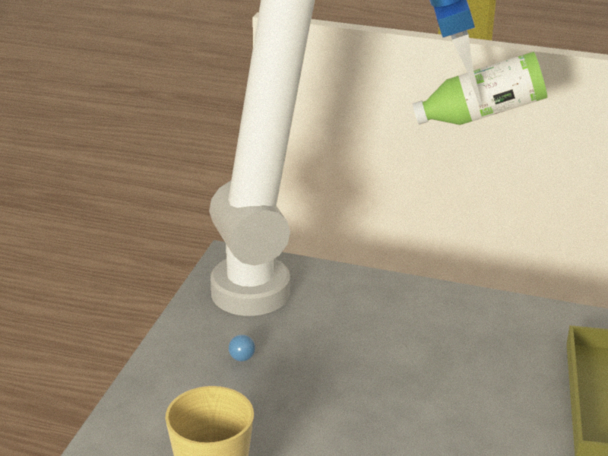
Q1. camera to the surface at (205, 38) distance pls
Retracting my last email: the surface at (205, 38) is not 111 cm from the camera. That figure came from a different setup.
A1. Roughly 412 cm.

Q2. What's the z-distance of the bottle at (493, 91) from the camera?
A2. It's about 145 cm away.

